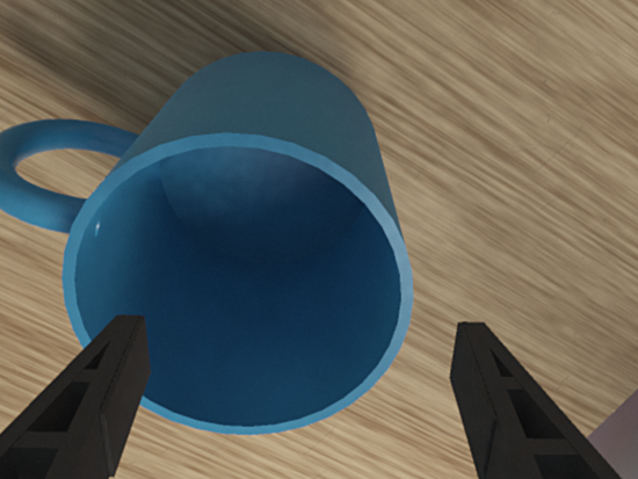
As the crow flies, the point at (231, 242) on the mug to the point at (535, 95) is 128mm.
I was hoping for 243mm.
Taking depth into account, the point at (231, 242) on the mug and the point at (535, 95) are 128mm apart.
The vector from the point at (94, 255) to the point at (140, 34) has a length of 94mm.
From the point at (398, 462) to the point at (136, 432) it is 125mm.
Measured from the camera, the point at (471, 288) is 274mm away.
